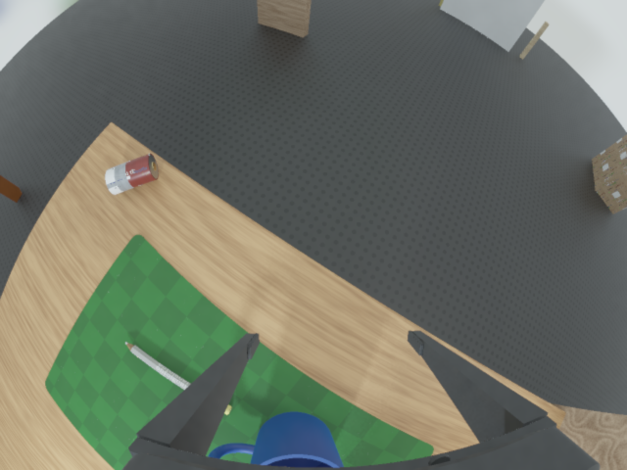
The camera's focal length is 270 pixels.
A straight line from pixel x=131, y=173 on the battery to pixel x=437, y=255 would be 99 cm long.
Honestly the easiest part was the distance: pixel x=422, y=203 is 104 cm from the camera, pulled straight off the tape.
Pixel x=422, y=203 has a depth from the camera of 104 cm.
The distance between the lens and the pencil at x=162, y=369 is 22 cm.
